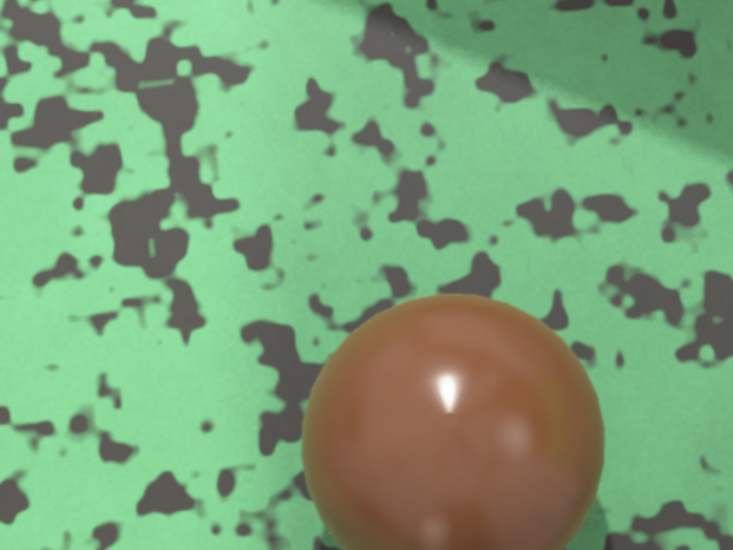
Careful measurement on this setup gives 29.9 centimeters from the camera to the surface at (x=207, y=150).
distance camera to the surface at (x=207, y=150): 29.9 centimeters
